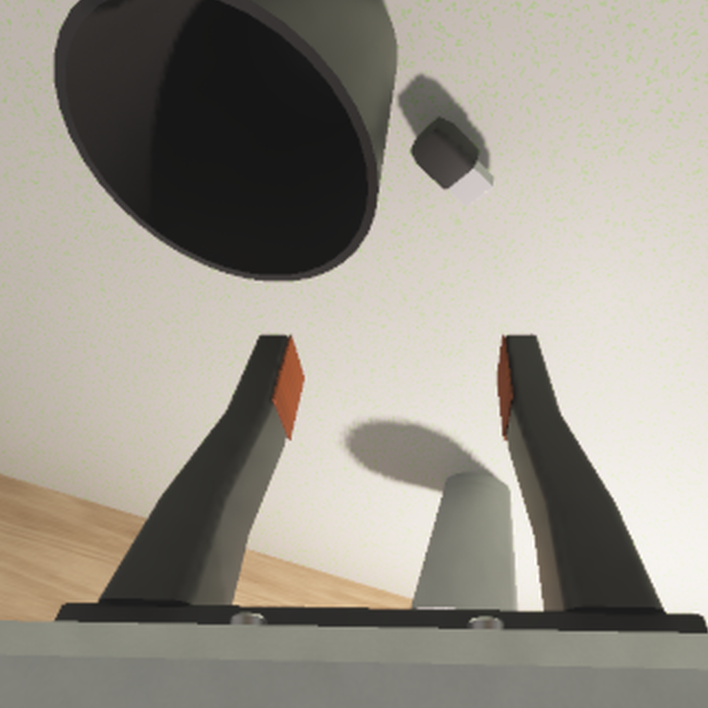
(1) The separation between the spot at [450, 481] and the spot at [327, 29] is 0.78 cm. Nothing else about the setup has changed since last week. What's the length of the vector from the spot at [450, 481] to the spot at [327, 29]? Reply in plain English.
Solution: 0.78 cm can't be right. It looks like about 39.8 cm.
